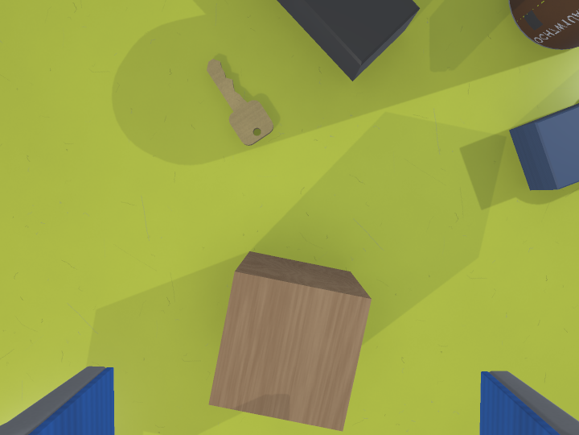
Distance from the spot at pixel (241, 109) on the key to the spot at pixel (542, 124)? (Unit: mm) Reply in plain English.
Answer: The distance is about 139 mm.
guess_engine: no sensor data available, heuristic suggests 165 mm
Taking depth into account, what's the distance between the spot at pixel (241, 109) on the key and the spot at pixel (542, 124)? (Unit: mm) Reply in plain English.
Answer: About 139 mm.
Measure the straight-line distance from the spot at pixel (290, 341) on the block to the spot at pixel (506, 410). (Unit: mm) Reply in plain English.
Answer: About 76 mm apart.
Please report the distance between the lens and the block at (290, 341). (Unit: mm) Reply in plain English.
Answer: Maybe 149 mm.
